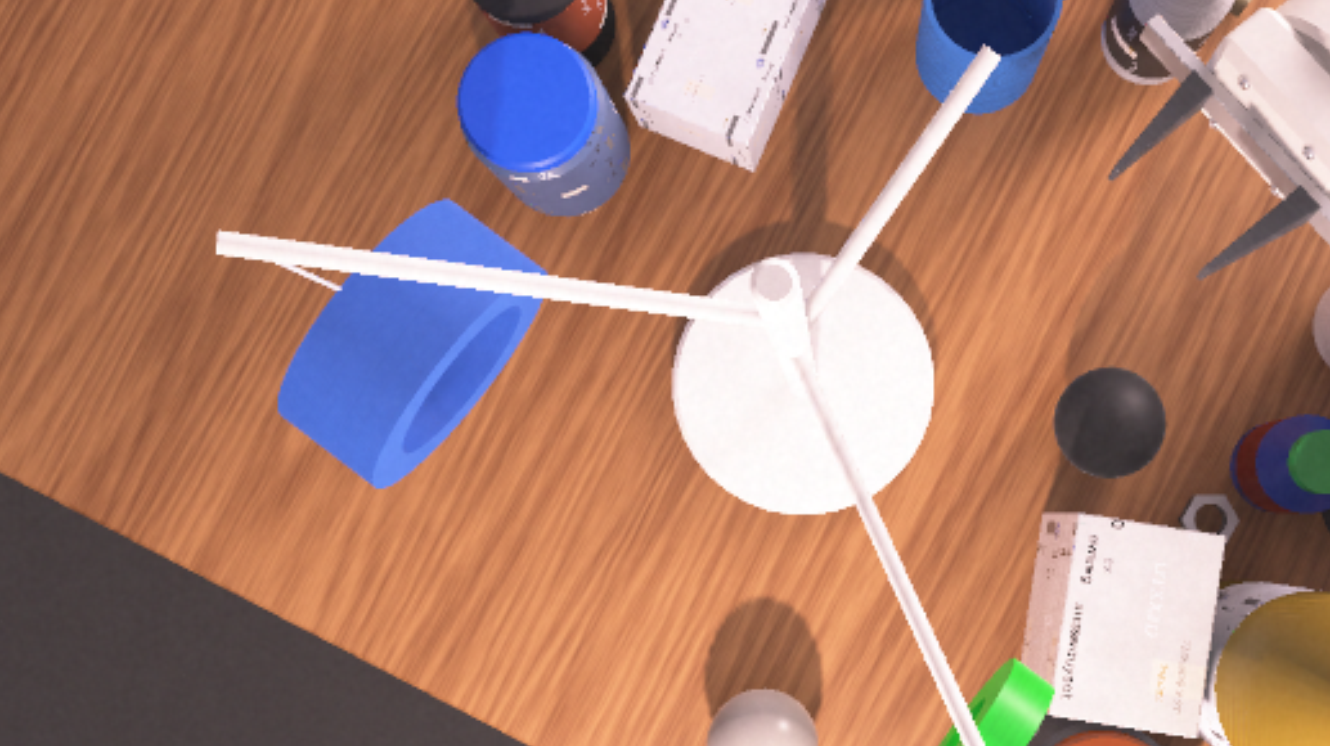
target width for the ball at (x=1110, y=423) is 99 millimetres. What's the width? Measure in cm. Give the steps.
Depth ~ 96.1 cm
Edges: (1071, 384), (1149, 462)
Span in the image = sqrt((1149 - 1071)**2 + (462 - 384)**2) = 110 px
Focal length ~ 1930 px
Real span = depth * span in the image / focal length = 96.1 * 110 / 1930 = 5.5 cm
